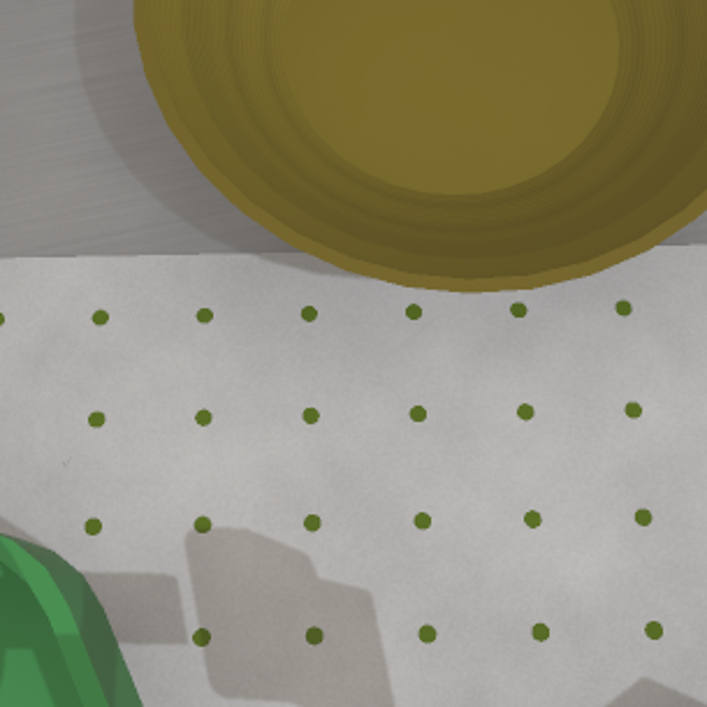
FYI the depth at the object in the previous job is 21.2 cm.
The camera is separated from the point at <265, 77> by 21.2 cm.
